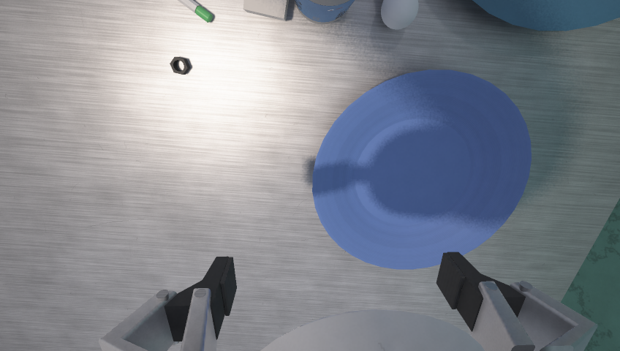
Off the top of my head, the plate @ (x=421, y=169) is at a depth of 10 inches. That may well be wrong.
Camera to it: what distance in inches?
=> The camera is 10.8 inches from the plate @ (x=421, y=169).
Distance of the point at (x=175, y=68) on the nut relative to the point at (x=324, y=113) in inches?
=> Looks like 5.3 inches.
